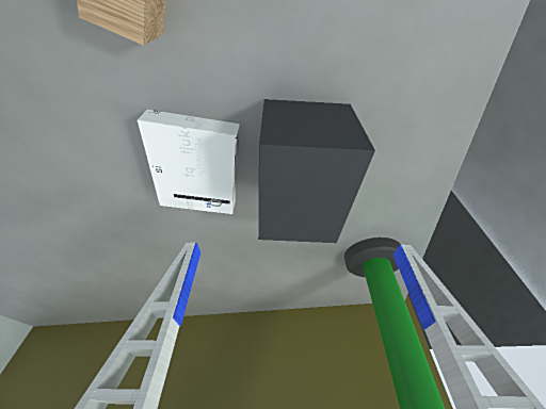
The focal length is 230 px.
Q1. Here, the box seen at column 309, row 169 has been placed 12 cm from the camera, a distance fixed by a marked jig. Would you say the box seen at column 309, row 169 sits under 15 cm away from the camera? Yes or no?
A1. Yes.

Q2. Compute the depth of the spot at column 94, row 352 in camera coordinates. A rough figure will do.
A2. Around 43 cm.

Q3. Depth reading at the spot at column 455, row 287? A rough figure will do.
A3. Around 150 cm.

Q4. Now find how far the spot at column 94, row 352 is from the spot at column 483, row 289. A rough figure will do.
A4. Around 204 cm.

